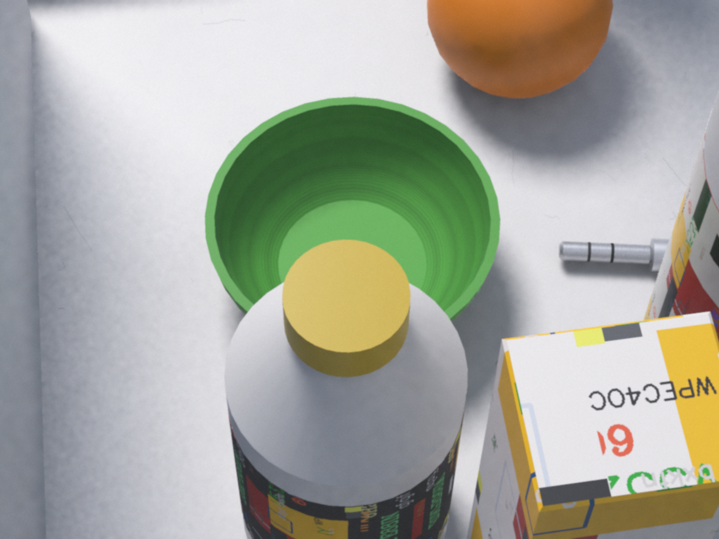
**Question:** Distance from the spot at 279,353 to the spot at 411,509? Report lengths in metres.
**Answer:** 0.063 m.

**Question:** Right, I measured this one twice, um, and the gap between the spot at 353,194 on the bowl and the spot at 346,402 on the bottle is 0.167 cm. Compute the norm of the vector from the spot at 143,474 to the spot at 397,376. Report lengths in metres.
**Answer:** 0.139 m.

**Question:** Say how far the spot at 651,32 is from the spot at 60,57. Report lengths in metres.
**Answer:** 0.209 m.

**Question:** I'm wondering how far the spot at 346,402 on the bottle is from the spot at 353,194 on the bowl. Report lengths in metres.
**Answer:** About 0.167 m, going by the photo. Is 0.167 cm a typo?

